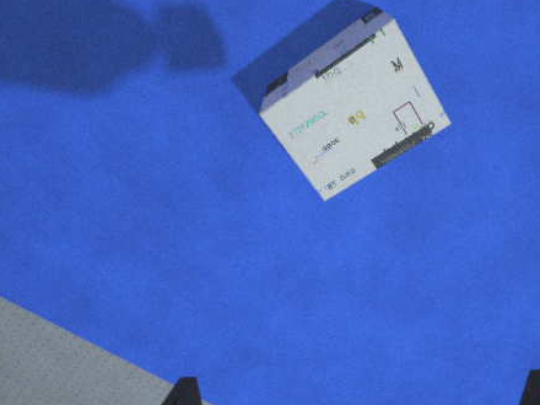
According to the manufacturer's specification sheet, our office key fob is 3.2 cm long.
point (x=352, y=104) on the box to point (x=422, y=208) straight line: 14.5 cm
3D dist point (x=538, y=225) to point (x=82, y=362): 151.9 cm
